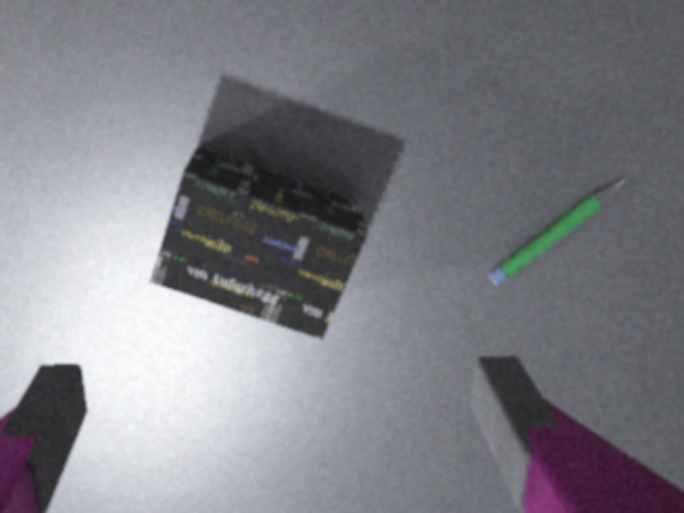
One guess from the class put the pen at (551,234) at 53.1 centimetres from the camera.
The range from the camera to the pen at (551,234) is 43.2 centimetres.
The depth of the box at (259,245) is 37.8 centimetres.
